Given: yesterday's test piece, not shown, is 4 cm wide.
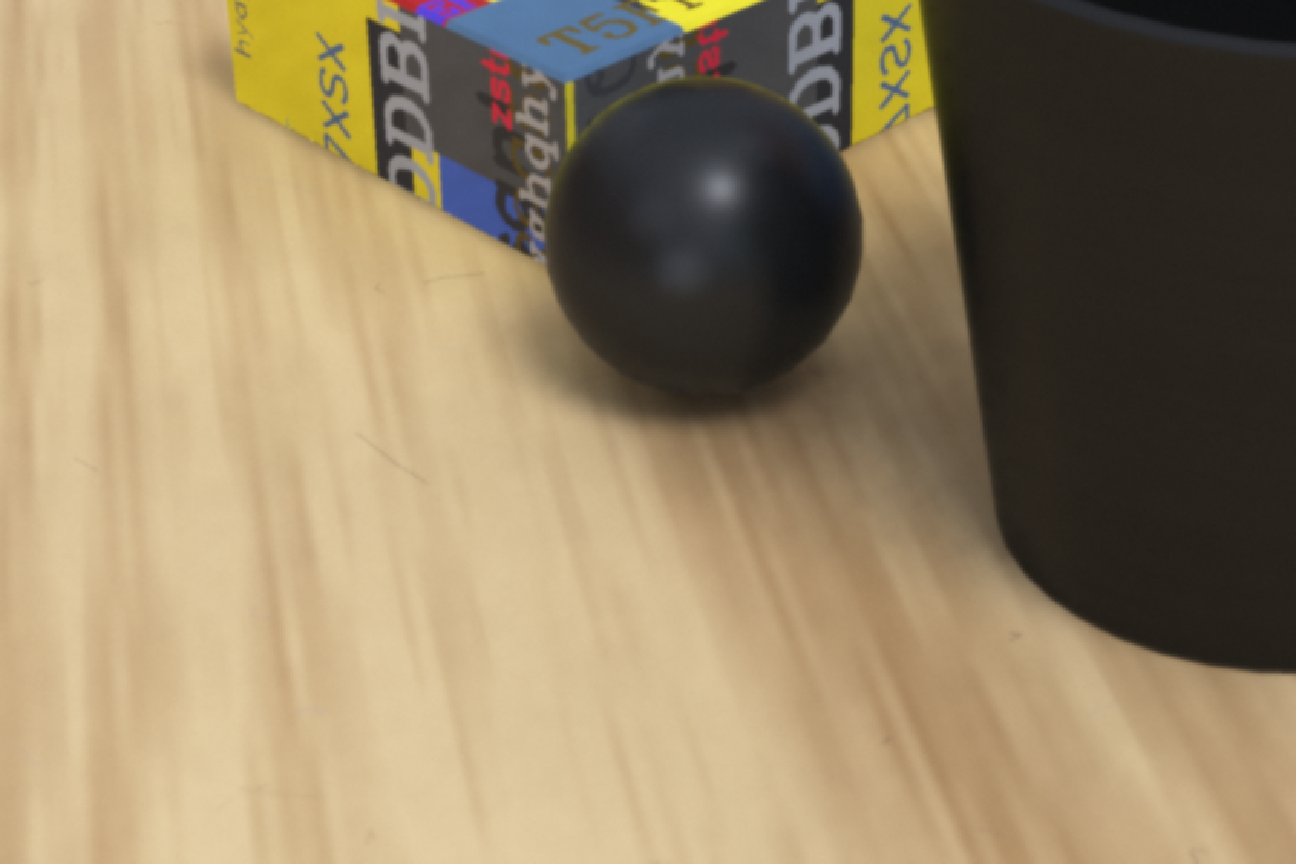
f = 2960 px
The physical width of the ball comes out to 4 cm.
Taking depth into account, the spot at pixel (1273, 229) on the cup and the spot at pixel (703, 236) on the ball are 8 cm apart.
